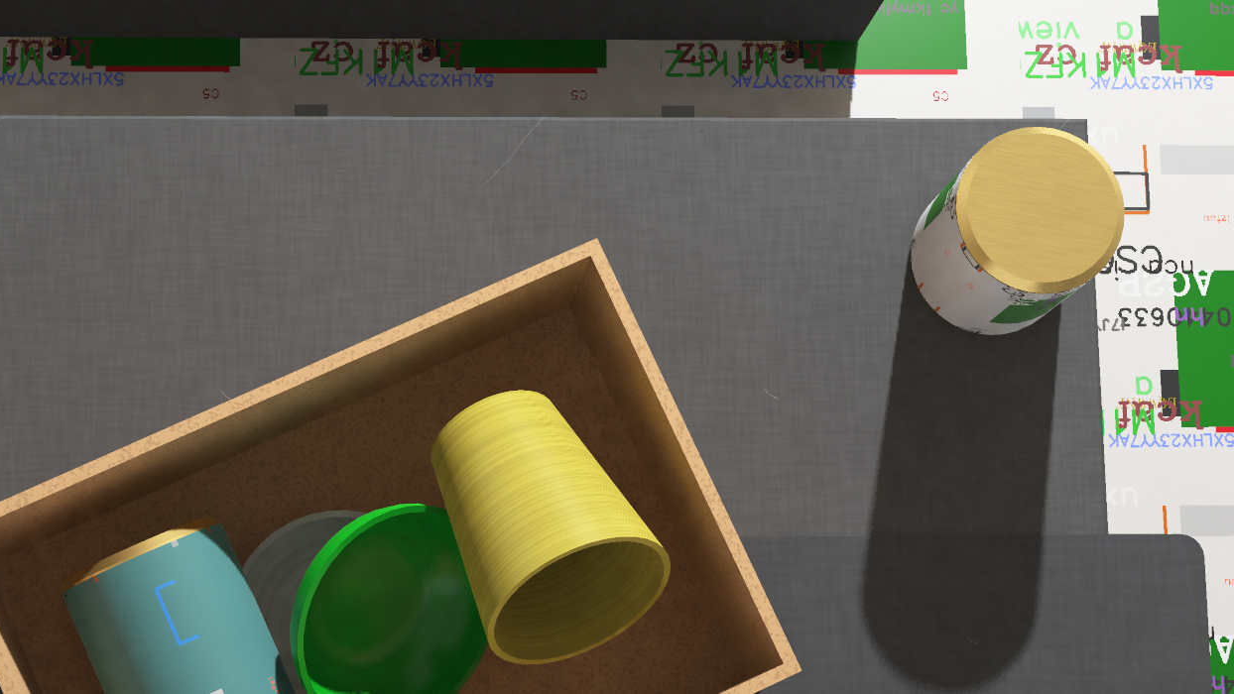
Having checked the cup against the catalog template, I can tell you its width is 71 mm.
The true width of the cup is 71 mm.
